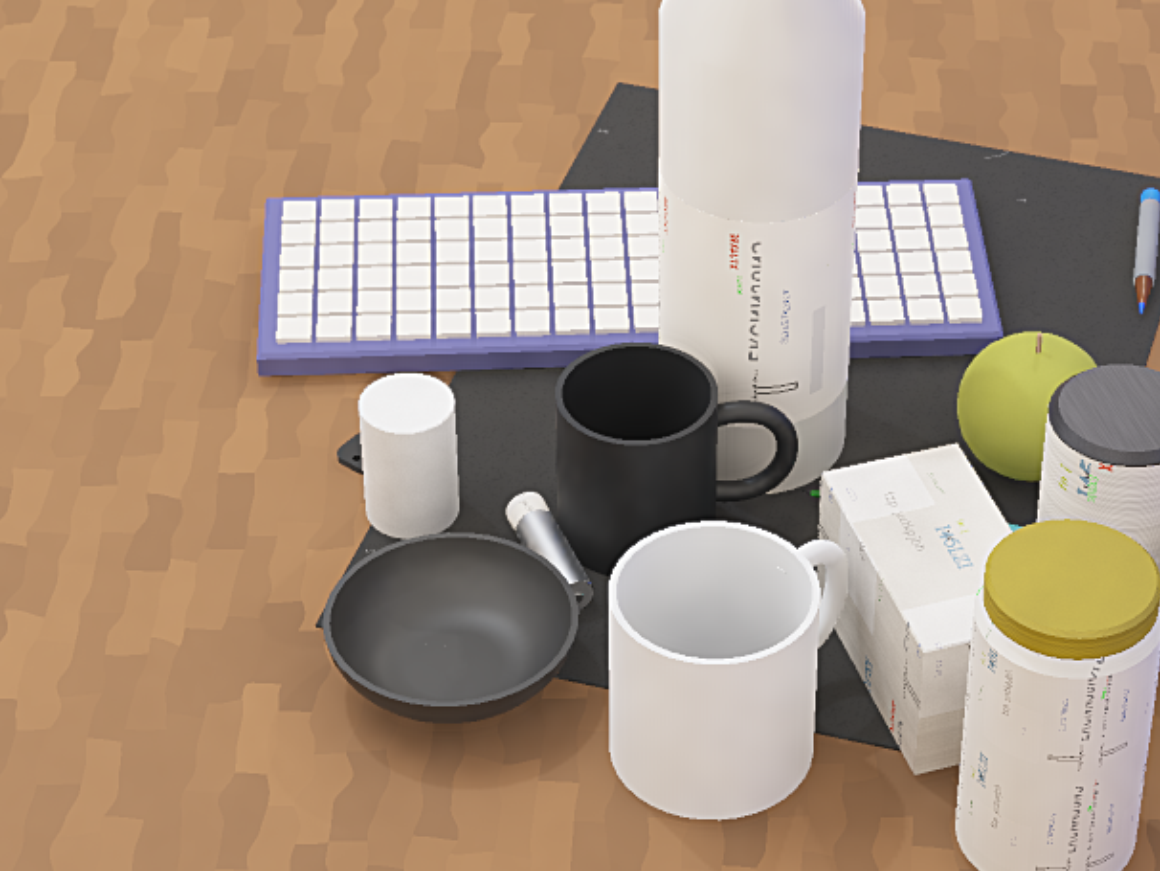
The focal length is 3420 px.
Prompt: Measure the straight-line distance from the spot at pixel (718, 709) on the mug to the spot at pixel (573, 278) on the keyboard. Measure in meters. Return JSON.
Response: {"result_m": 0.36}

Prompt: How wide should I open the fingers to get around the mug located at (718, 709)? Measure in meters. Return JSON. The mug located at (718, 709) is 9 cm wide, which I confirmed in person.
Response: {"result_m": 0.09}

